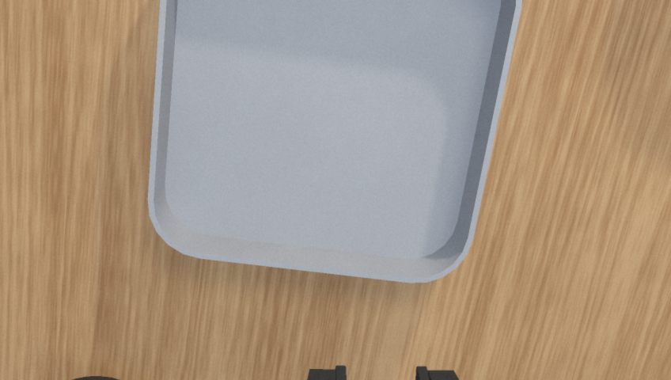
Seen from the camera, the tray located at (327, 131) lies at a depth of 39cm.
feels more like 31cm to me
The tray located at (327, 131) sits 39cm from the camera.
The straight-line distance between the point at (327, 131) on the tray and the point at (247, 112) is 5cm.
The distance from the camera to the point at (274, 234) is 40cm.
